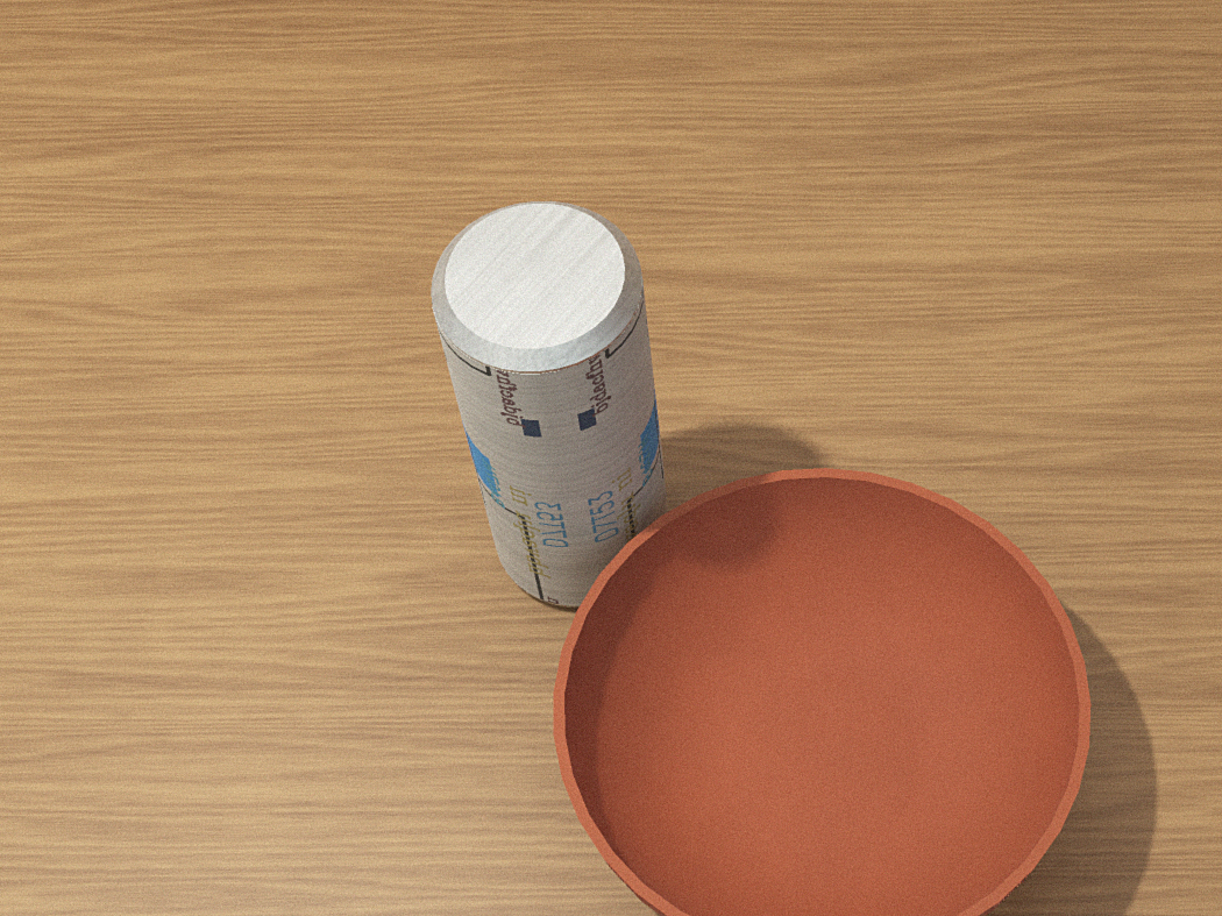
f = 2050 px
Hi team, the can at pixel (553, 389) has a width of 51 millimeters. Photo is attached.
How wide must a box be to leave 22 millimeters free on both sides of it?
95 millimeters
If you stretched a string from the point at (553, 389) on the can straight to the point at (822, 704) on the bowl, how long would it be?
139 millimeters
